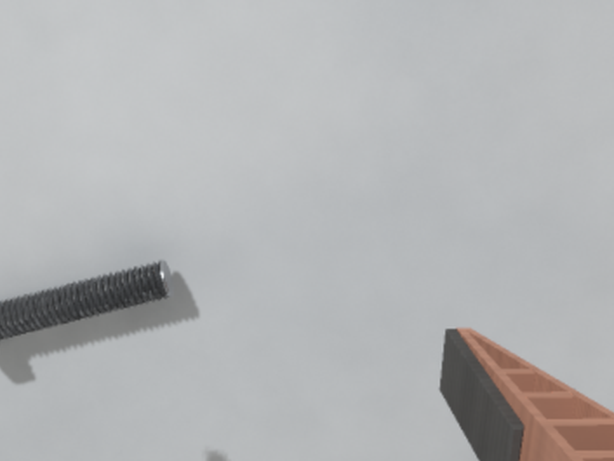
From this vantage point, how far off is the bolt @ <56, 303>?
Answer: Its depth is about 200 millimetres.
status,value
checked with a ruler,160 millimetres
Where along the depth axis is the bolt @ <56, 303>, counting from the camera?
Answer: 160 millimetres from the camera.
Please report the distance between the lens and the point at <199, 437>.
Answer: 188 millimetres.
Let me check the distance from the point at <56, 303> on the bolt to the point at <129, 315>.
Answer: It comes to 21 millimetres.
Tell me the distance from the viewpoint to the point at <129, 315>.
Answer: That's 174 millimetres.
